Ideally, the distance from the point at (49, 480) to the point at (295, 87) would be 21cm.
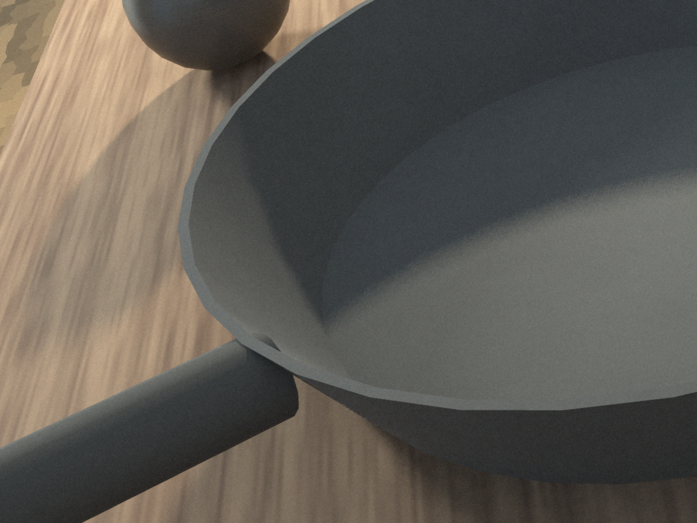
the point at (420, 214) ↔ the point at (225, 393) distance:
12.6cm
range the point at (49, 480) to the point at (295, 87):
17.9cm
